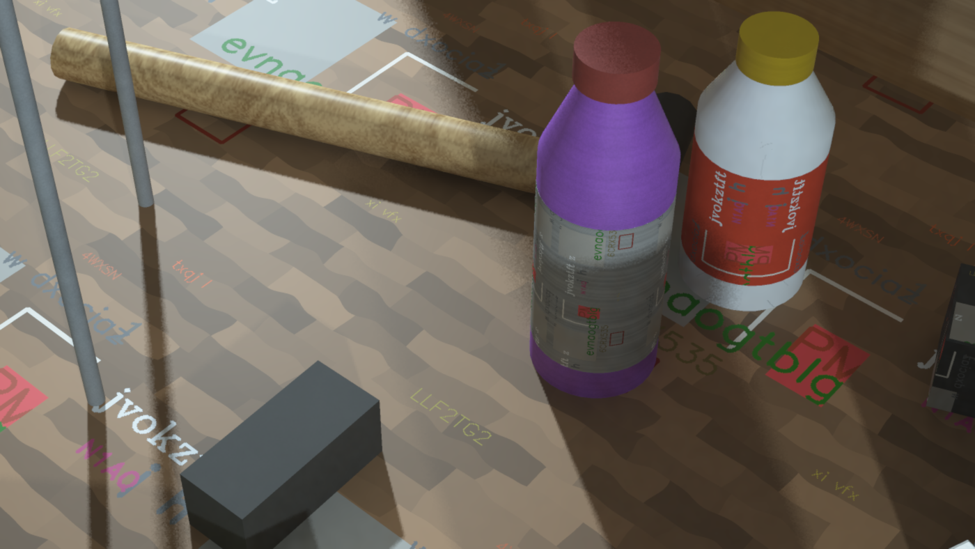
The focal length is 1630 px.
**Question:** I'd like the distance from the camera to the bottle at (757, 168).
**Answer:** 631 millimeters

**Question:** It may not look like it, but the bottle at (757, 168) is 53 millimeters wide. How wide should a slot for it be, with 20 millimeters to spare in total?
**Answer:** 73 millimeters

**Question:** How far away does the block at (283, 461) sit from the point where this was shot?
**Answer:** 591 millimeters

